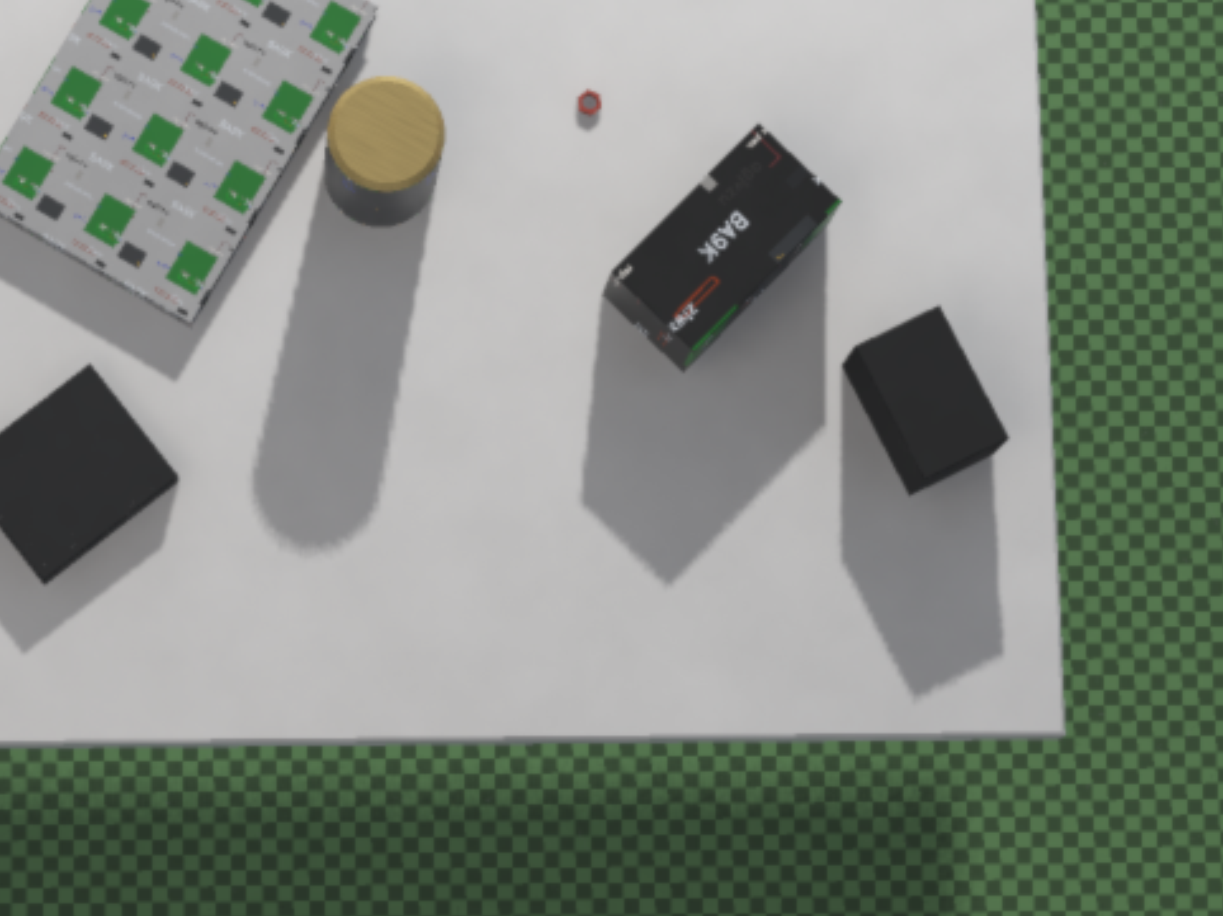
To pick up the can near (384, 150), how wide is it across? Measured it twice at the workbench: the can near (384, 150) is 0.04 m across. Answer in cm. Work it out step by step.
Actual size = 4.0 cm (as stated)
There's nothing to calculate: the width is 4.0 cm.
